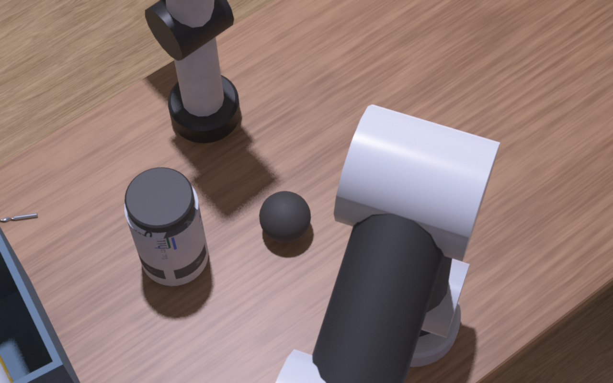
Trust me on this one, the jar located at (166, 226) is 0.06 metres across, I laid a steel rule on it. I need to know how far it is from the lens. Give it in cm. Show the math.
Physical size = 6.0 cm (given)
Edge pixels: (132, 237), (200, 215)
Apparent size = sqrt((200 - 132)^2 + (237 - 215)^2) = 71 px
Focal length: about 1100 px
Depth = focal length * physical size / apparent size = 1100 * 6.0 / 71 = 93.0 cm
